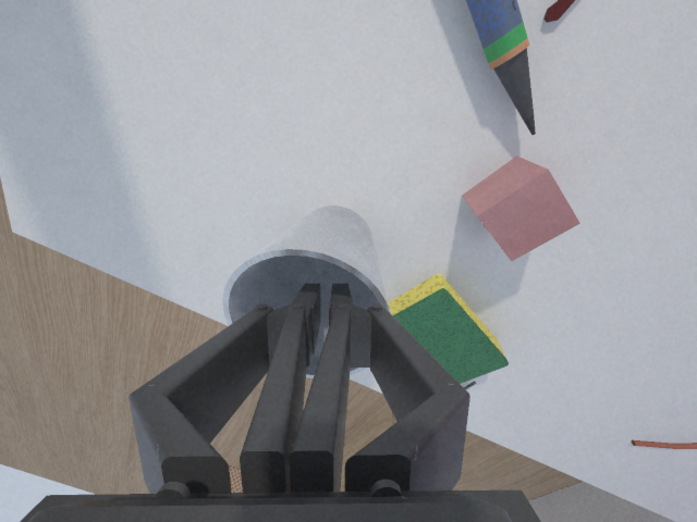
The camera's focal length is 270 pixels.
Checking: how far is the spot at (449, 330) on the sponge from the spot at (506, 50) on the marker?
176 mm
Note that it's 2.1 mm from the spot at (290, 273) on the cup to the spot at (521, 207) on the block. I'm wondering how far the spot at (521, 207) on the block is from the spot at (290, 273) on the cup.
Roughly 150 mm. The 2.1 mm figure must have the wrong number or unit.
